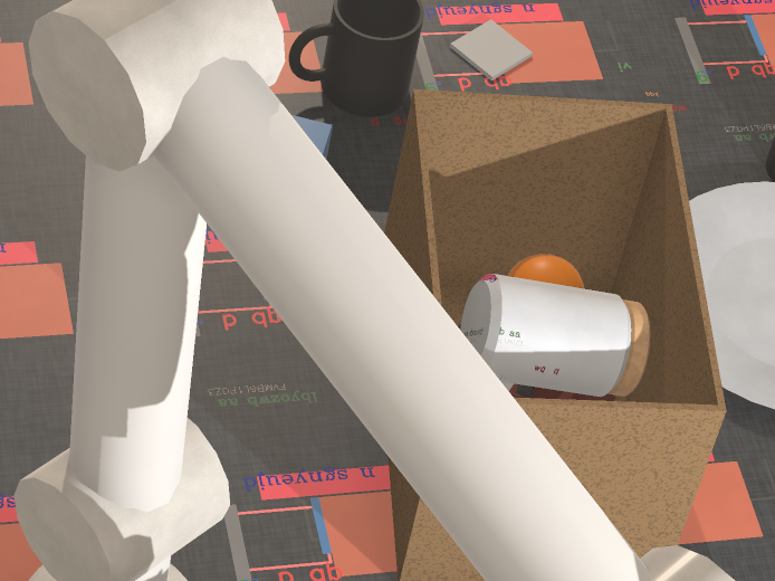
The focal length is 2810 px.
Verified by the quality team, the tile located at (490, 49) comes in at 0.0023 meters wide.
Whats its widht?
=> I think there's been a mix-up: it looks like 0.05 meters, not 0.0023 meters.
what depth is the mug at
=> 2.33 meters
